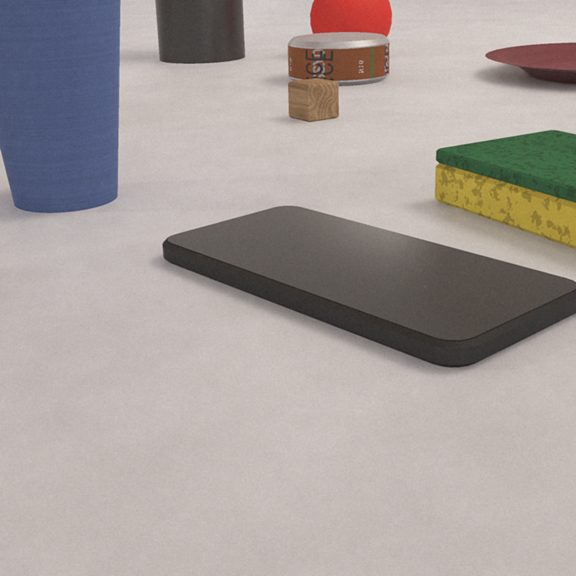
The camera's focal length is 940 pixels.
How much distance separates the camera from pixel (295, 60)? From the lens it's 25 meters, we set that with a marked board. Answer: It looks closer to 0.766 meters, so I'd double-check that 25 meters.
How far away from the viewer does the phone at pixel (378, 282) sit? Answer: 0.307 meters
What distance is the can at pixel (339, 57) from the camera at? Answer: 0.745 meters
